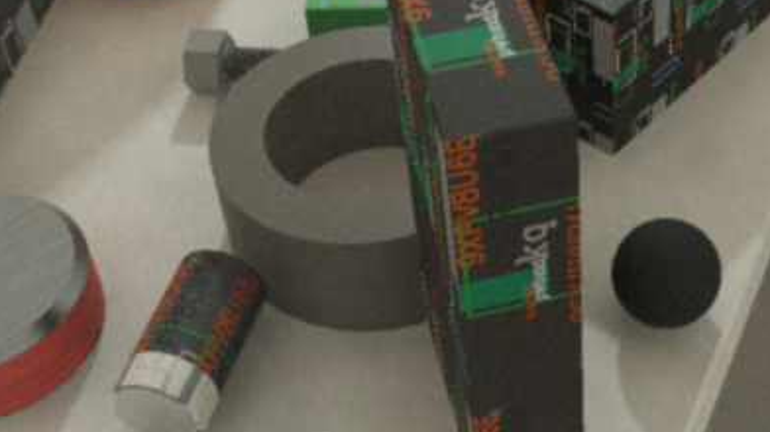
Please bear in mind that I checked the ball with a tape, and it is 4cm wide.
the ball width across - 4cm
